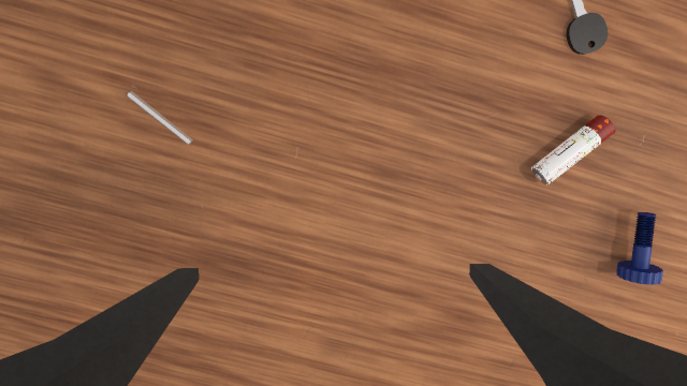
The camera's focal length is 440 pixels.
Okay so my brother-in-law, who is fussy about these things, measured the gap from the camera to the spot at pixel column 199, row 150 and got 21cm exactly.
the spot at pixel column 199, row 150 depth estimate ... 21cm.
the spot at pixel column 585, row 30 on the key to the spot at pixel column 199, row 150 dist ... 19cm.
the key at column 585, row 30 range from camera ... 20.3cm.
